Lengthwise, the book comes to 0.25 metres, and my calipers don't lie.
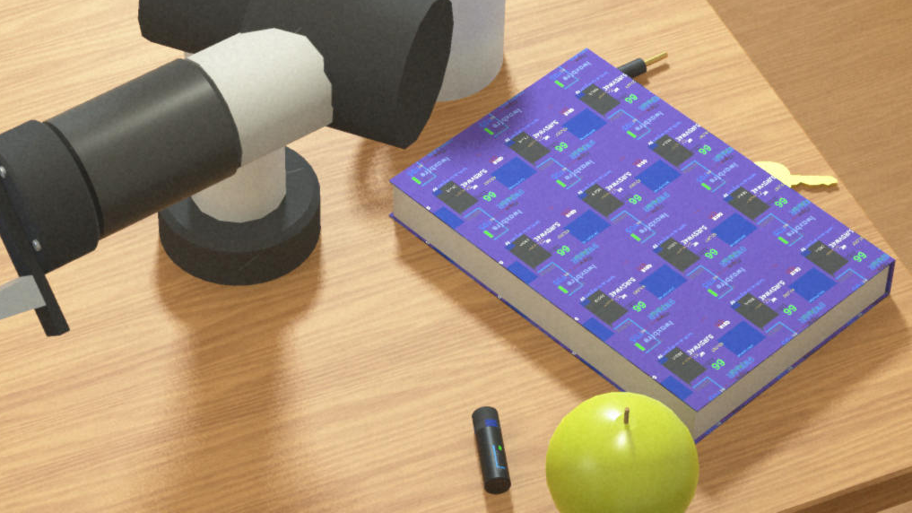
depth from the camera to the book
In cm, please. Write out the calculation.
Real span ≈ 25.0 cm (given)
Edges: (474, 123), (805, 359)
Apparent span = √((805 − 474)² + (359 − 123)²) = 407 px
Focal length ≈ 3290 px
Depth = focal length × real span / apparent span = 3290 × 25.0 / 407 = 202.1 cm
